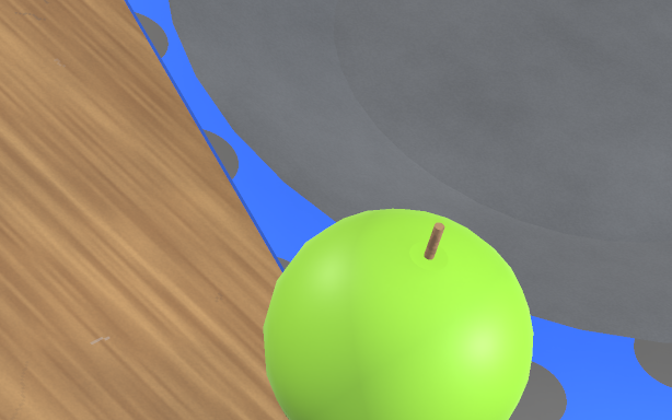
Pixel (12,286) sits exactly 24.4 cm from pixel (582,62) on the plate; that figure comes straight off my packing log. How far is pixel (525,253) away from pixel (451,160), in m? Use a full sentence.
A string stretched from pixel (525,253) to pixel (451,160) would measure 0.052 m.

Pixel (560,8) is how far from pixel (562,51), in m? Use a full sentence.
The 3D distance between pixel (562,51) and pixel (560,8) comes to 0.026 m.

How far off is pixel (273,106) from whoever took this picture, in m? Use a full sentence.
Along the camera's viewing axis, pixel (273,106) is 0.763 m out.

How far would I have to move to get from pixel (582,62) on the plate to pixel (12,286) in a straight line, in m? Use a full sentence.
The Euclidean distance from pixel (582,62) on the plate to pixel (12,286) measures 0.244 m.

